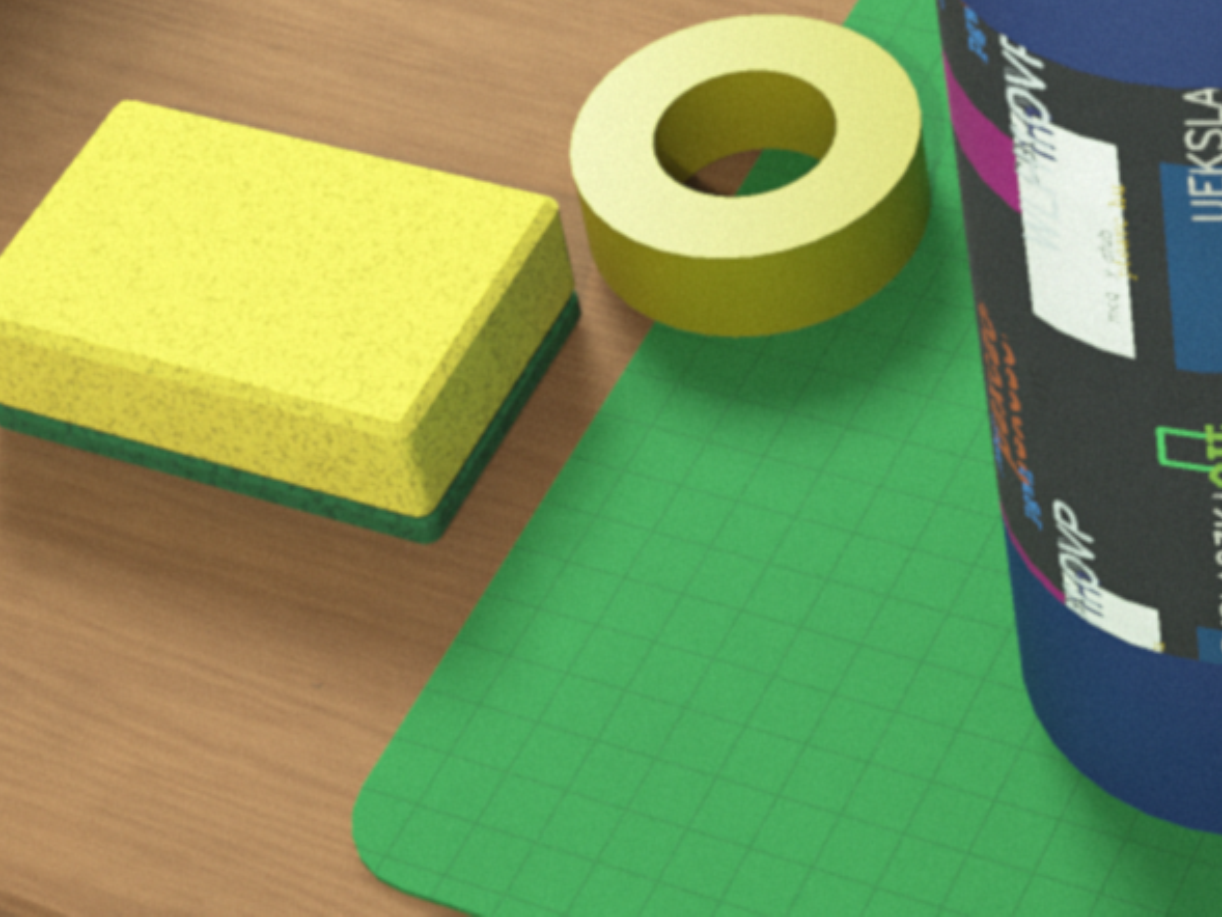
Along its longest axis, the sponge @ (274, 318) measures 9 cm.
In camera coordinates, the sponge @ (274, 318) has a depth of 66 cm.
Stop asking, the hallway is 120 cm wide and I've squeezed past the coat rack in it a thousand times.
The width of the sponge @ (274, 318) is 6 cm.
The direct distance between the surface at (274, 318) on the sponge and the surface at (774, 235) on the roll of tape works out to 8 cm.
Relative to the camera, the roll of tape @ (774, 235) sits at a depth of 67 cm.
